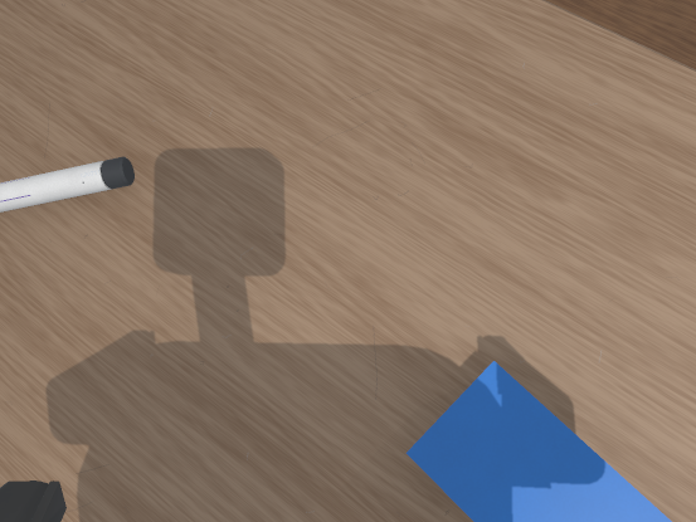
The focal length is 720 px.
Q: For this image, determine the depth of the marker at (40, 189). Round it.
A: approximately 35 cm
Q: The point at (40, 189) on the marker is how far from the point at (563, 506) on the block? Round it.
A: approximately 27 cm
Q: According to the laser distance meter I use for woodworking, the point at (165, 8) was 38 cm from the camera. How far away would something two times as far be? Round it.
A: 76 cm
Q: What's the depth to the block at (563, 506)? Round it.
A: approximately 25 cm
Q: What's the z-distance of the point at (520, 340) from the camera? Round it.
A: approximately 30 cm
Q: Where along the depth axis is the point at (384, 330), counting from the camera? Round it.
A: approximately 31 cm
